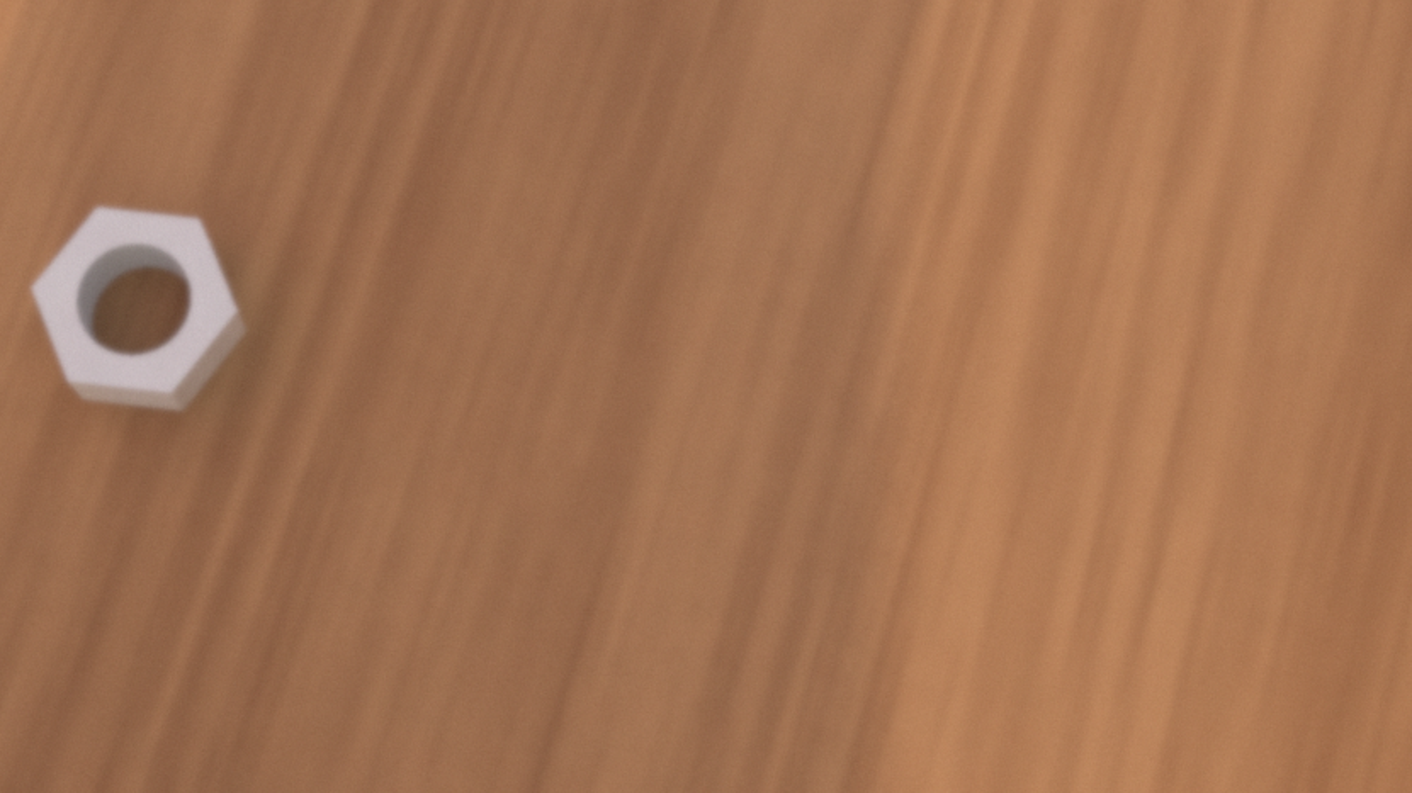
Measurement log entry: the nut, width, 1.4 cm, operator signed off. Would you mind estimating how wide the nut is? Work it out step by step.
Physical size ≈ 1.4 cm (your figure)
There's nothing to calculate: the width is 1.4 cm.
